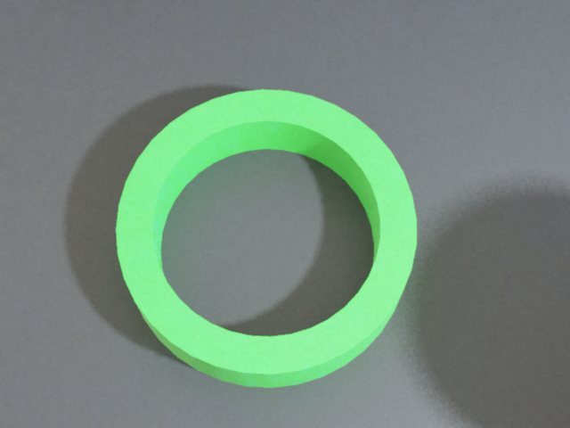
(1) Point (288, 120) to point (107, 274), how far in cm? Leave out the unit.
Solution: 8.3
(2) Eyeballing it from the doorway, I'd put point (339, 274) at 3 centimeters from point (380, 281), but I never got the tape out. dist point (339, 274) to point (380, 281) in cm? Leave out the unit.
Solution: 2.8
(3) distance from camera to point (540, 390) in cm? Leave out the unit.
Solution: 34
